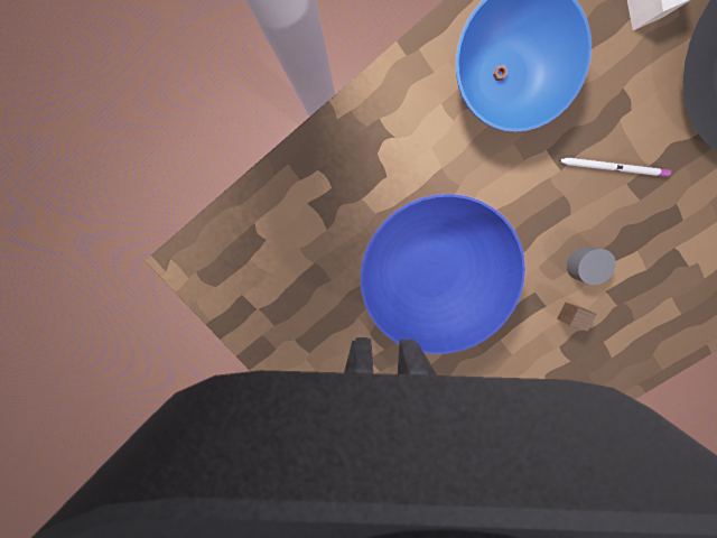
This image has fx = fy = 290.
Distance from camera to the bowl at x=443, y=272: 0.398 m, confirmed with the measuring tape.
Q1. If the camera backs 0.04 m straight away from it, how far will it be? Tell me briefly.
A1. That would be 0.438 m.

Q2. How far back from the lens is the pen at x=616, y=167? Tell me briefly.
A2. It's 0.365 m away.

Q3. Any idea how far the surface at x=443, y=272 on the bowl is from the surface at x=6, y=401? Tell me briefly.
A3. It comes to 2.269 m.

